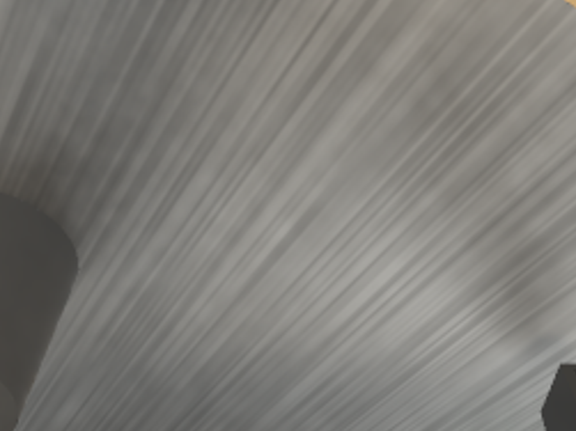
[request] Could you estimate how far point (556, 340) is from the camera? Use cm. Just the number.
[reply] 11.9
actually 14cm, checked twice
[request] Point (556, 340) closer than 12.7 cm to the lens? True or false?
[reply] False
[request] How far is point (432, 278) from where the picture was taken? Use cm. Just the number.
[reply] 13.1
